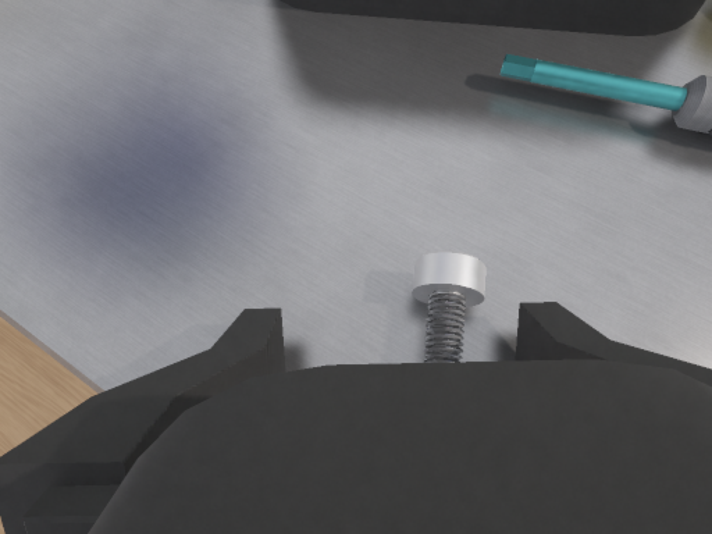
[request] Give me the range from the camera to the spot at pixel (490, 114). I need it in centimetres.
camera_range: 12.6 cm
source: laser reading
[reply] The answer is 12.6 cm.
